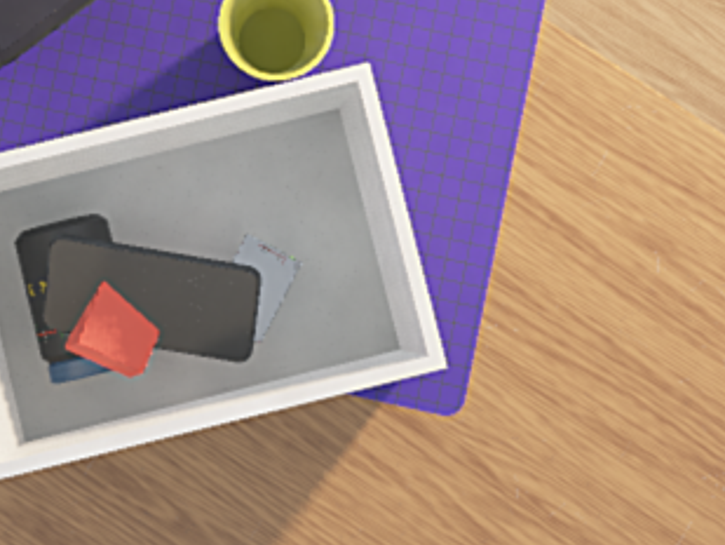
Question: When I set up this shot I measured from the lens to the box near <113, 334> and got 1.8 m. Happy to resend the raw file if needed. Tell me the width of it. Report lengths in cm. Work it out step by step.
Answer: Depth = 180.0 cm (given)
Opposite edges: (83, 315), (151, 348)
Size in the image = √((151 - 83)² + (348 - 315)²) = 76 px
Focal length ≈ 2310 px
Actual size = depth × size in the image / focal length = 180.0 × 76 / 2310 = 5.9 cm
